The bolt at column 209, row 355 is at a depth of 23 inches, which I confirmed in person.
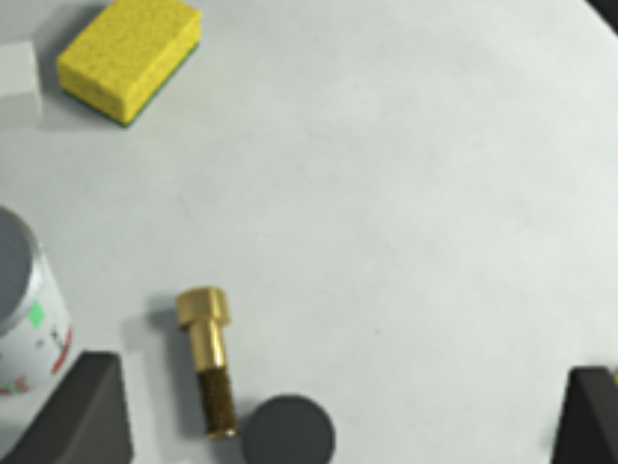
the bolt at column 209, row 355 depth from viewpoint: 23 inches
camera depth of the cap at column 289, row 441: 22.4 inches
